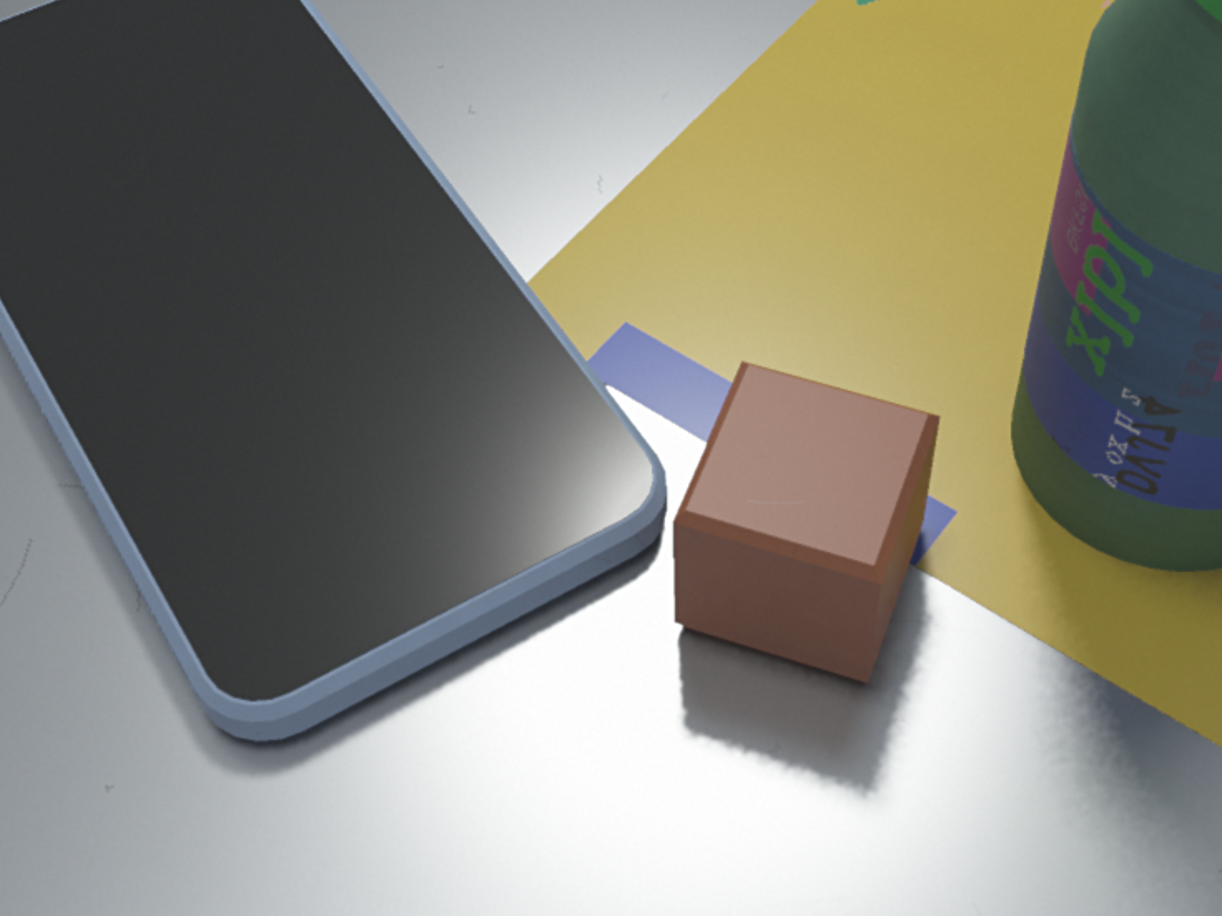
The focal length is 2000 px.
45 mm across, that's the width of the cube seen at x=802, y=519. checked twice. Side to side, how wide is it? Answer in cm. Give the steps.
True size ≈ 4.5 cm (given)
Answer: 4.5 cm
